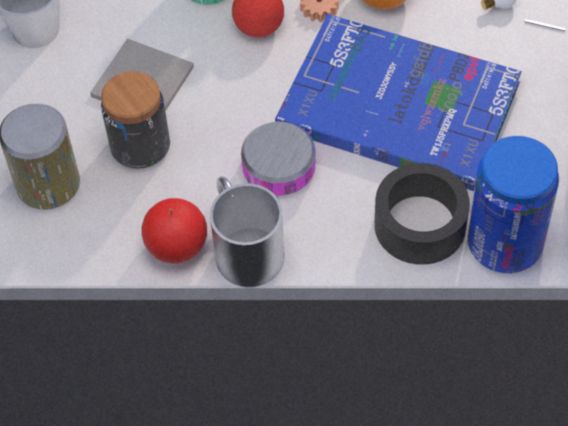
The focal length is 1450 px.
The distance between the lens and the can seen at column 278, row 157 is 1.6 m.
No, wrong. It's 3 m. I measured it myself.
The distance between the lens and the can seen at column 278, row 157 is 3 m.
